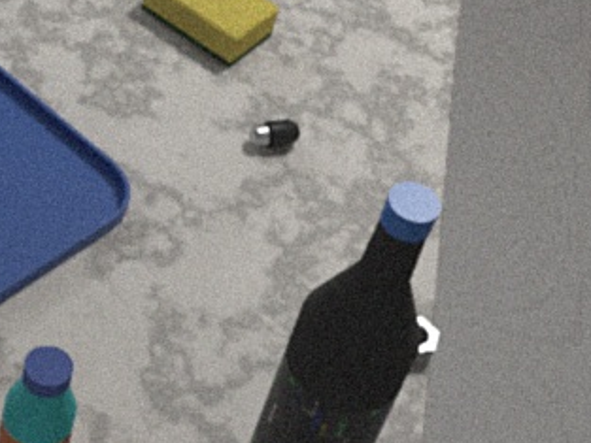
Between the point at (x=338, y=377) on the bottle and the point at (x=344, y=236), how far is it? I'd say 336 mm.
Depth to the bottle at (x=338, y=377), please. Roughly 961 mm from the viewpoint.
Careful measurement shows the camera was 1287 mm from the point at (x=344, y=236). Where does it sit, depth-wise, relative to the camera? The depth is 1287 mm.
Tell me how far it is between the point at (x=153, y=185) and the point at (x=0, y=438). I get 320 mm.
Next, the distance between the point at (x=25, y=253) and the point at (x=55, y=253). It comes to 25 mm.
